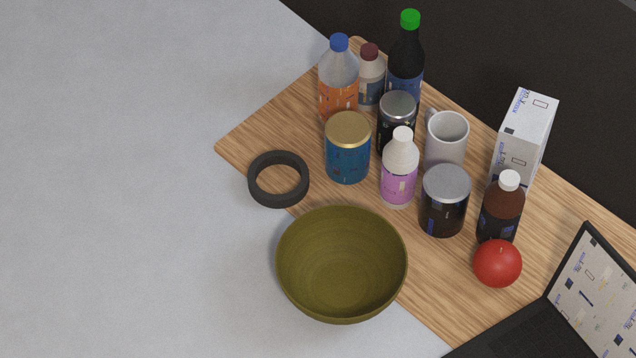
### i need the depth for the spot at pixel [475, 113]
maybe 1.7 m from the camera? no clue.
2.26 m

